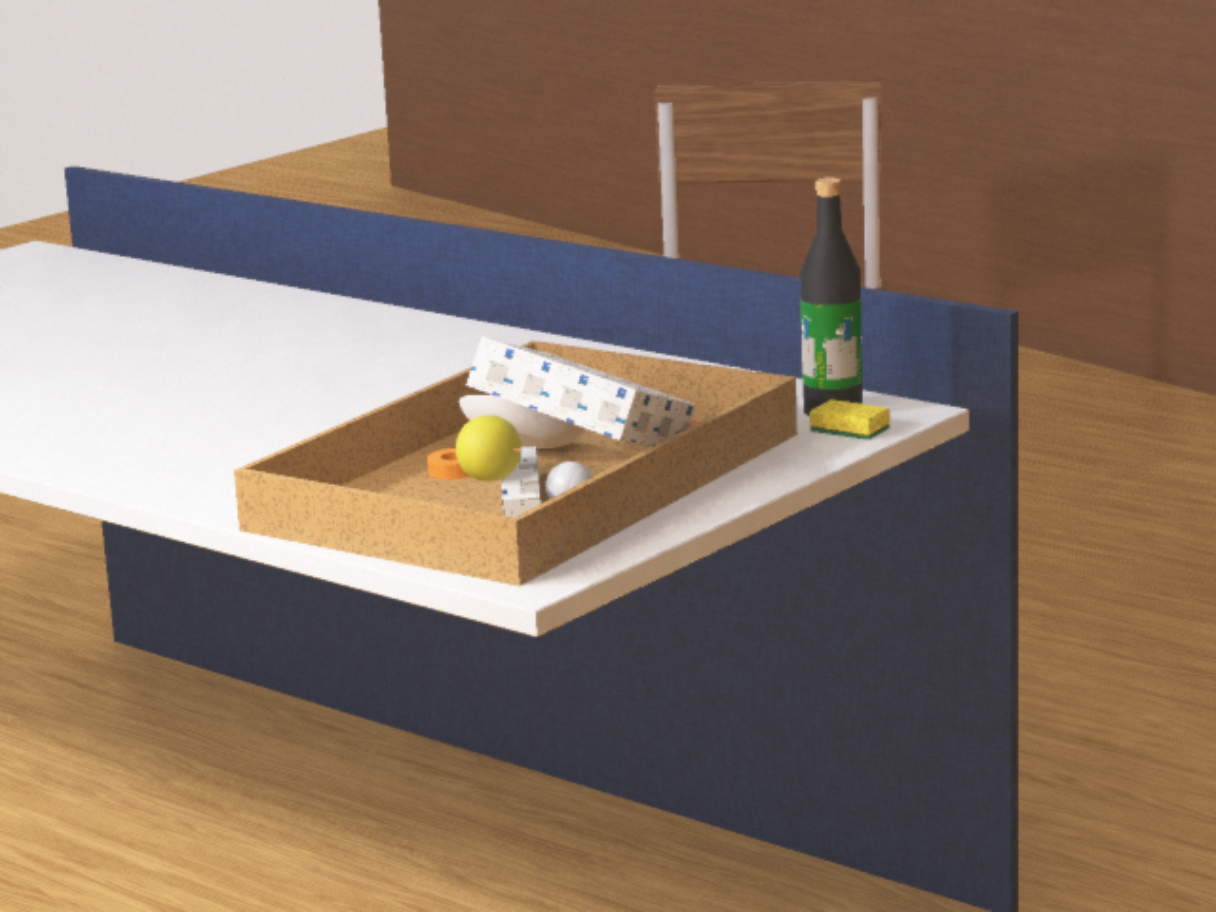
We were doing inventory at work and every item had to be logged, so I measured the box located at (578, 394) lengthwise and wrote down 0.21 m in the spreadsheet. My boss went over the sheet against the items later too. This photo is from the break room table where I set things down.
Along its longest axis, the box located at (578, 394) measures 0.21 m.
